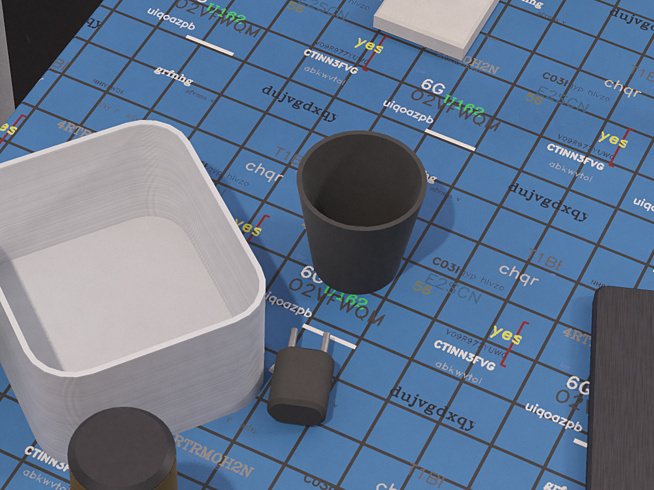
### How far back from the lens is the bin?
123.8 centimeters

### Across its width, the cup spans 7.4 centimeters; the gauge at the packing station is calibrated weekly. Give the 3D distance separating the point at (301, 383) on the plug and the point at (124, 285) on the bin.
14.2 centimeters

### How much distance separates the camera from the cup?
132.3 centimeters

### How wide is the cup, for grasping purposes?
7.4 centimeters

